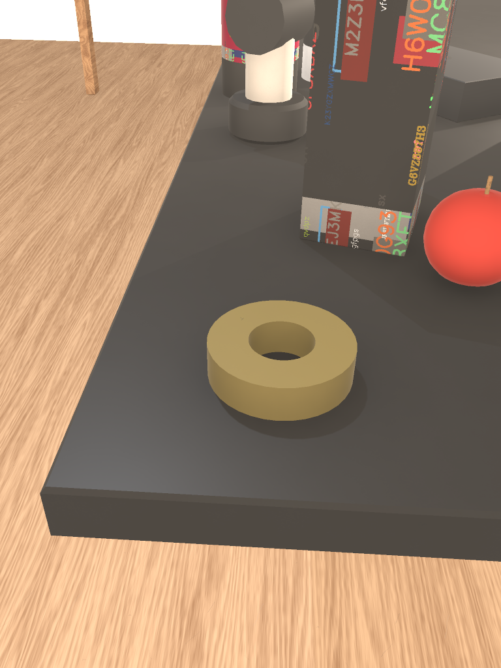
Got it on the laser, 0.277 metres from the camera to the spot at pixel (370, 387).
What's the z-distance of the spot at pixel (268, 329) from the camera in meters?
0.288 metres
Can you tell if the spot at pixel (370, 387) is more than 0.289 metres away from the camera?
no
